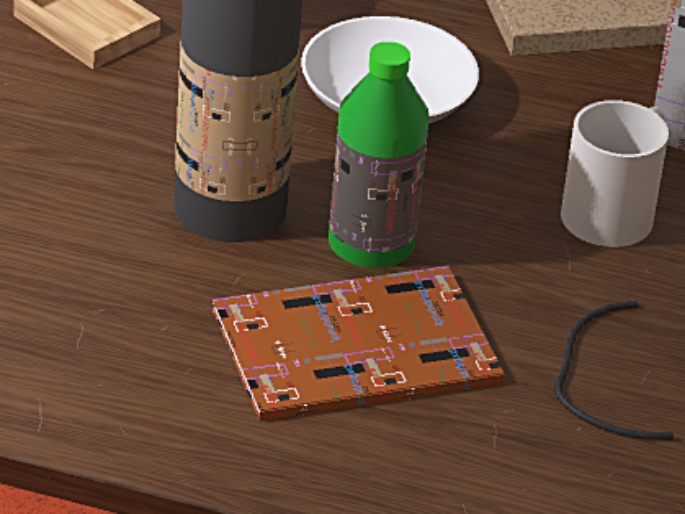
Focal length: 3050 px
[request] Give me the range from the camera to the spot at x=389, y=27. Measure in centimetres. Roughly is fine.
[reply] 253cm
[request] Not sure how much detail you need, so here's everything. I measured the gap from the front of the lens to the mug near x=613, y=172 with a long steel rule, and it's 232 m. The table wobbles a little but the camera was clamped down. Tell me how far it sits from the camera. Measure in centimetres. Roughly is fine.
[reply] About 232cm, going by the photo. Is 232 m a typo?
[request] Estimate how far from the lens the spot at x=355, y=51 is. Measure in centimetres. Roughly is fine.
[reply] 252cm
